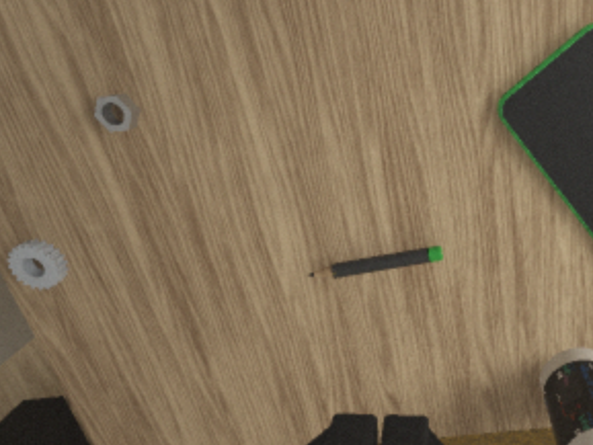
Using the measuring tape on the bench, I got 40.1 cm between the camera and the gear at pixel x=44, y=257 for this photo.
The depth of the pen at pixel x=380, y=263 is 34.3 cm.
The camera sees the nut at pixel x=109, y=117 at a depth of 35.8 cm.
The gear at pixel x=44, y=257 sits 40.1 cm from the camera.
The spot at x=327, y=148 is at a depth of 33.5 cm.
